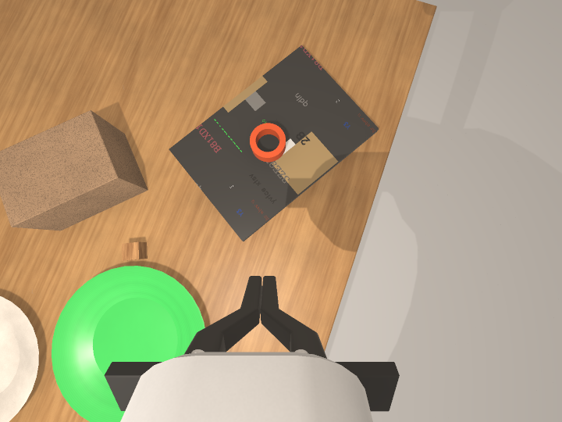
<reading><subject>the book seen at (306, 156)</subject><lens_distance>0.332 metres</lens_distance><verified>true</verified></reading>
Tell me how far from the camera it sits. 0.332 metres.
